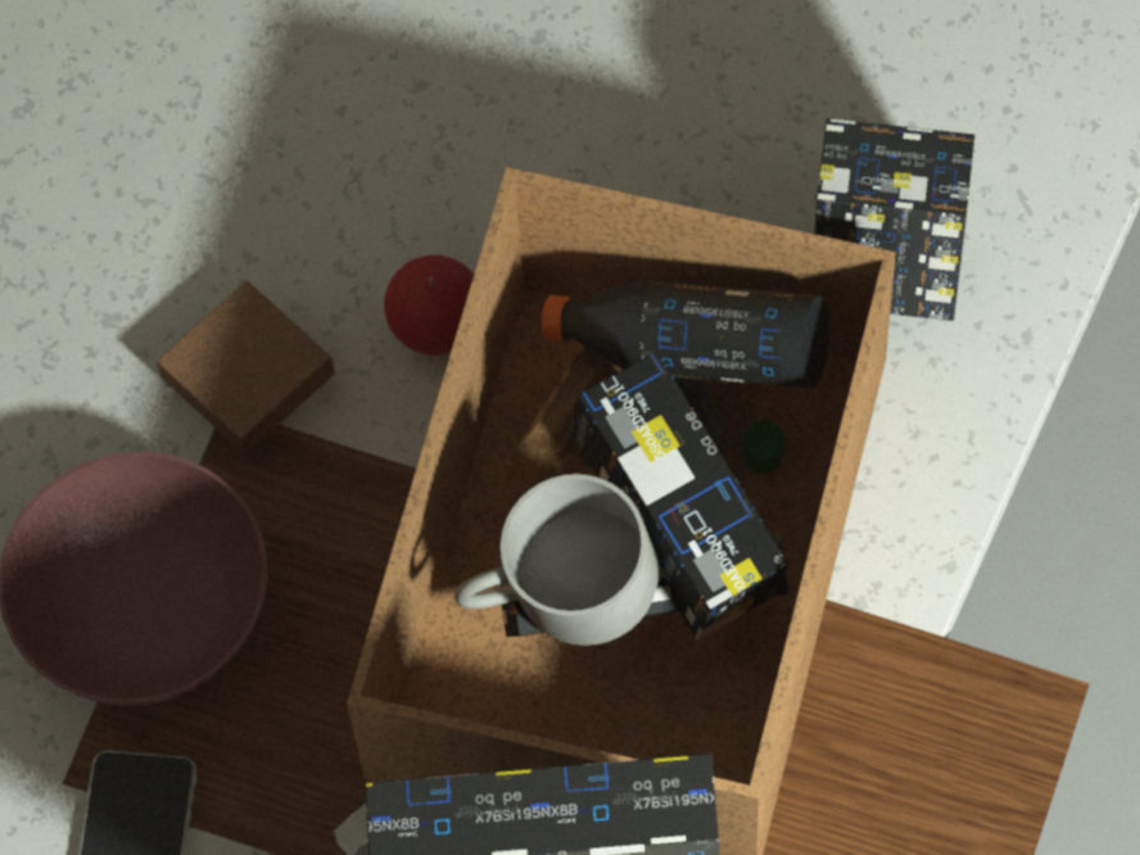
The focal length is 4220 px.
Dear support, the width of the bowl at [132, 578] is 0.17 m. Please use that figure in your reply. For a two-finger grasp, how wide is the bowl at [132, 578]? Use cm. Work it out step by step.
Physical size = 17.0 cm (your figure)
There's nothing to calculate: the width is 17.0 cm.
